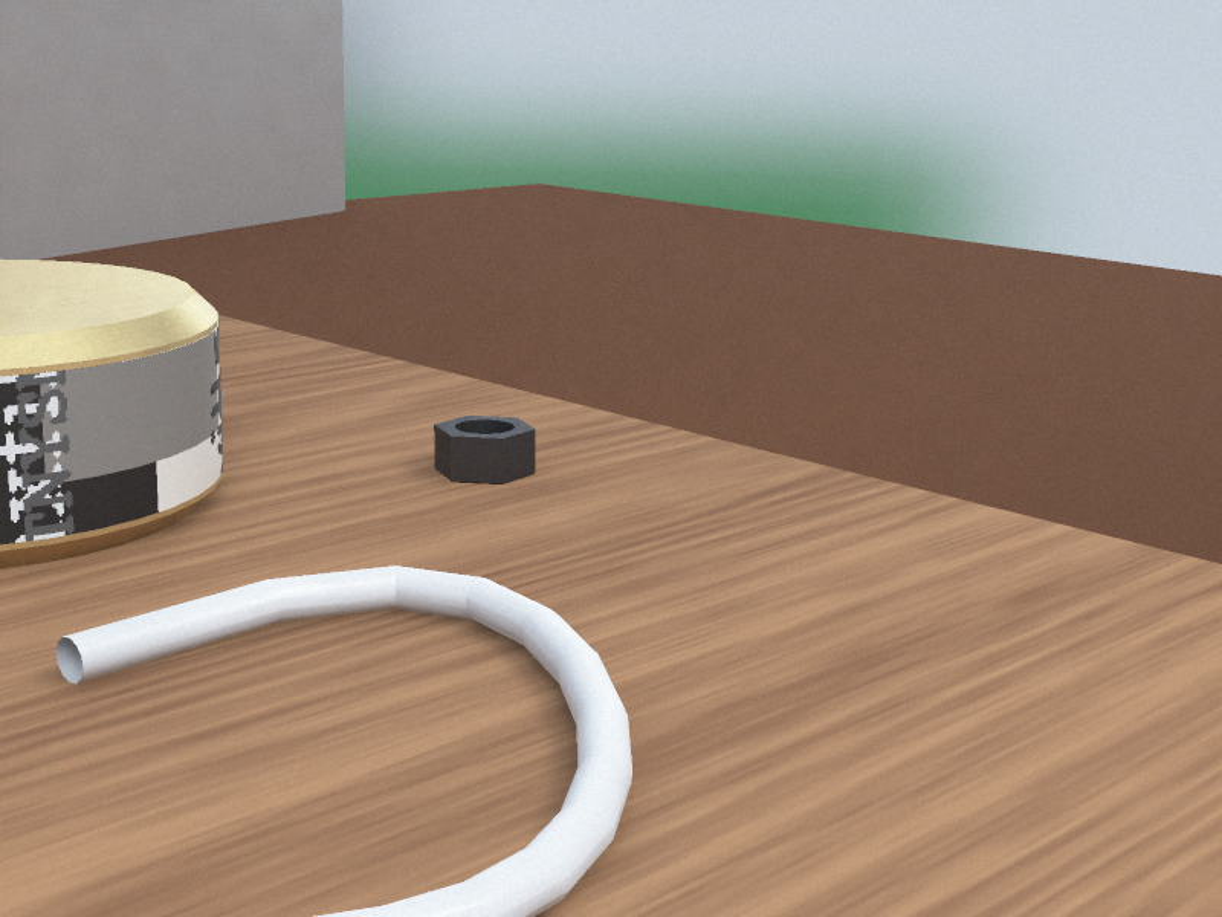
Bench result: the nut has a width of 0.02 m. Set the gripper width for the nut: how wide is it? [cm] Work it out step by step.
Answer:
Real size ≈ 2.0 cm (from the question)
No estimate is needed, so the answer is 2.0 cm.
